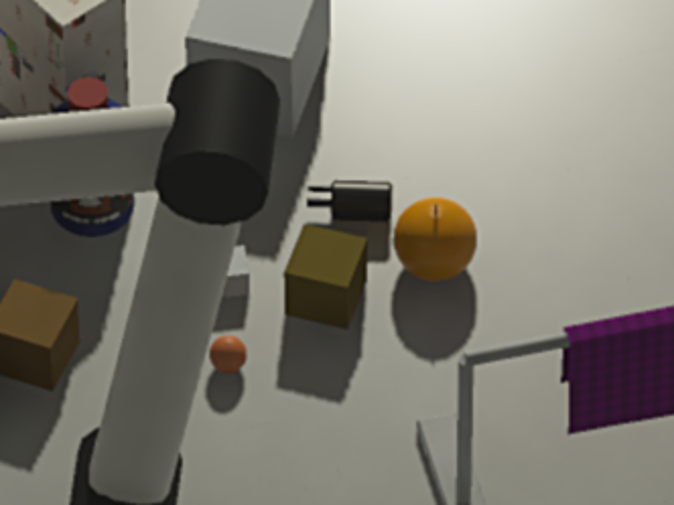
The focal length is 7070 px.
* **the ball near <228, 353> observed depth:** 17.3 feet
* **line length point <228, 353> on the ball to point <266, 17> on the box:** 0.9 feet
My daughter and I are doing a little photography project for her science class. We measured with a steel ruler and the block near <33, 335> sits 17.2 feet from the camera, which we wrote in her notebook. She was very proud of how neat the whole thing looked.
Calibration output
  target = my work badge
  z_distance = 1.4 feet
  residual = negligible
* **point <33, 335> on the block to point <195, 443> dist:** 0.5 feet
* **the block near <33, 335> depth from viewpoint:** 17.2 feet
